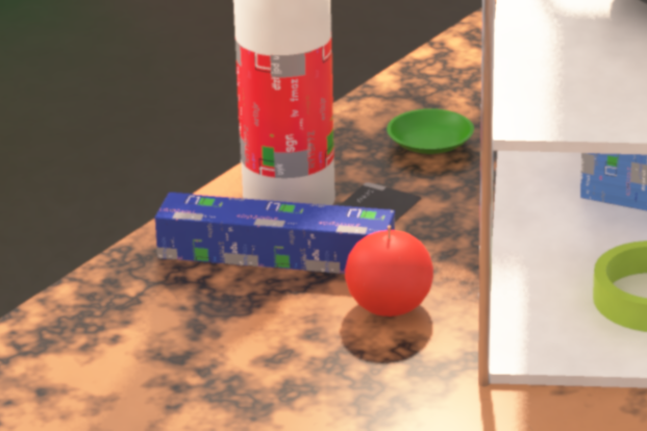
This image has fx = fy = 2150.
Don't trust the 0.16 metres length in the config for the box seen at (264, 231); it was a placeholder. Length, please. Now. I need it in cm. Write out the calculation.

Distance from the camera ≈ 167.5 cm
Edge pixels: (156, 224), (359, 241)
Apparent size = √((359 - 156)² + (241 - 224)²) = 204 px
Physical size = distance from the camera × apparent size / focal length = 167.5 × 204 / 2150 = 15.9 cm
